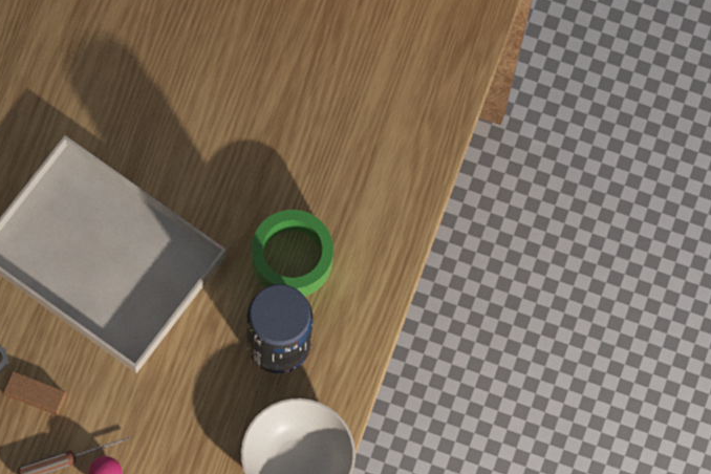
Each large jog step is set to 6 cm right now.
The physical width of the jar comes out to 8 cm.
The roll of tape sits 432 cm from the camera.
